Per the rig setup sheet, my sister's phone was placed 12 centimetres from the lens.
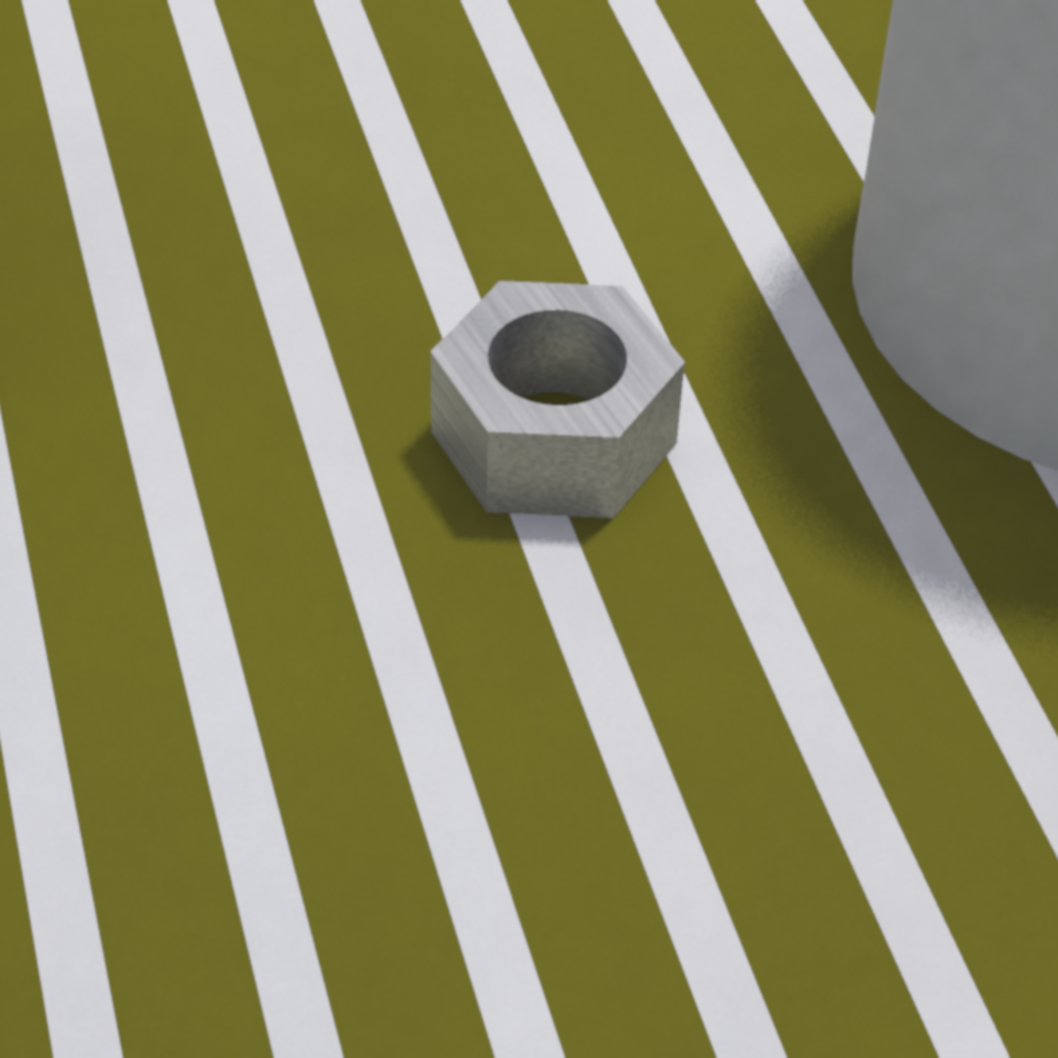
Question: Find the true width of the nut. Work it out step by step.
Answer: Depth ≈ 35.0 cm
Endpoints: (431, 393), (680, 404)
Span in pixels = √((680 - 431)² + (404 - 393)²) = 249 px
Focal length ≈ 2390 px
True span = depth × span in pixels / focal length = 35.0 × 249 / 2390 = 3.6 cm
